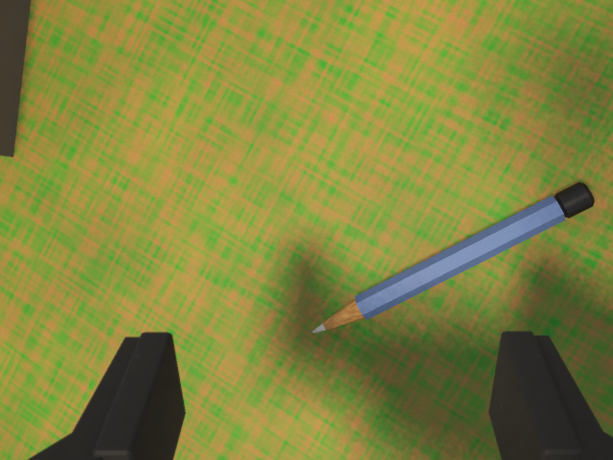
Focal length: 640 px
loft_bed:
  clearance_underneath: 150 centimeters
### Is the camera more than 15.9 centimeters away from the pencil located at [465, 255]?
Yes.

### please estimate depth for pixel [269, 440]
About 21.5 centimeters.

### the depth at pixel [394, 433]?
About 20.4 centimeters.

